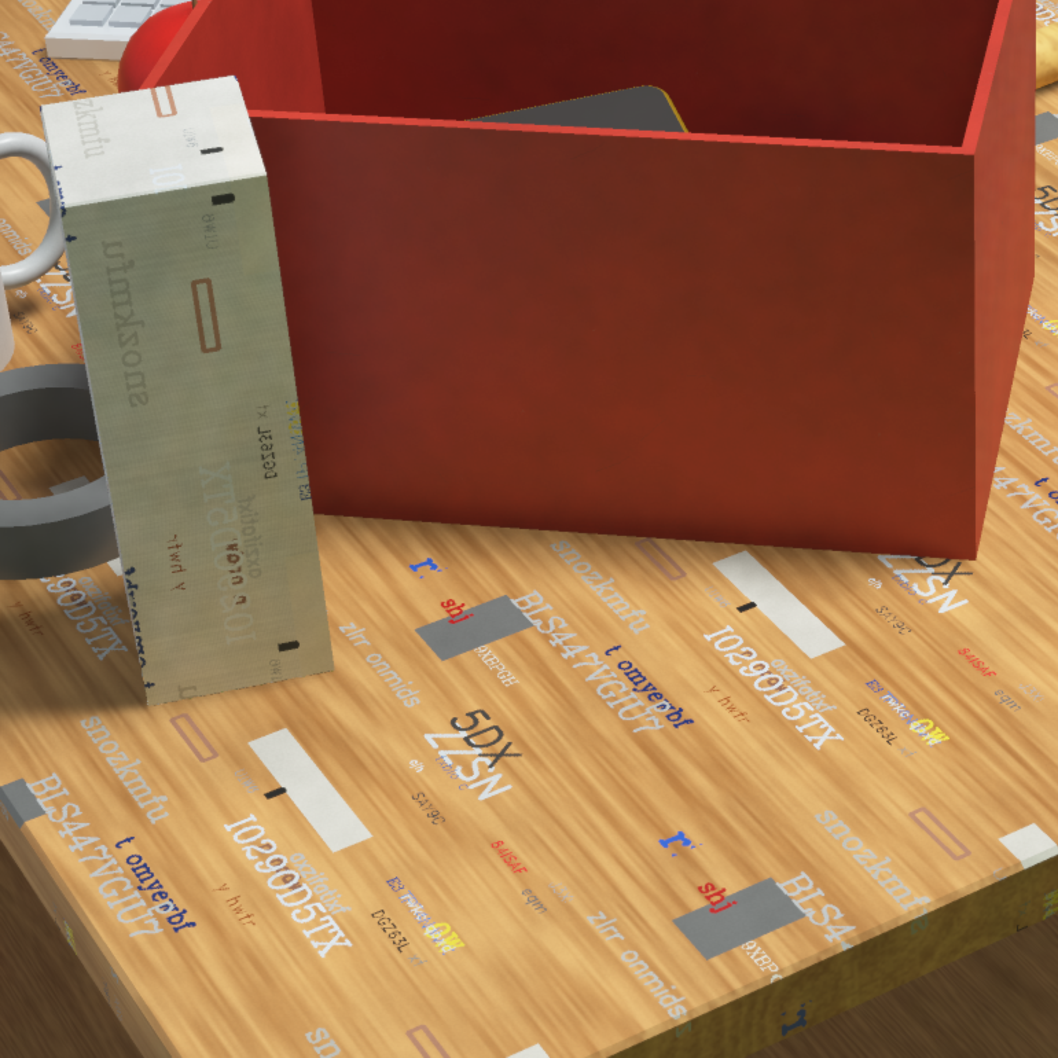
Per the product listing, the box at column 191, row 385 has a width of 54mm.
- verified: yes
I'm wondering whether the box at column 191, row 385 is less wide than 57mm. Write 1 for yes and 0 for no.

1

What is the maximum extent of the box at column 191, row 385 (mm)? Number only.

174

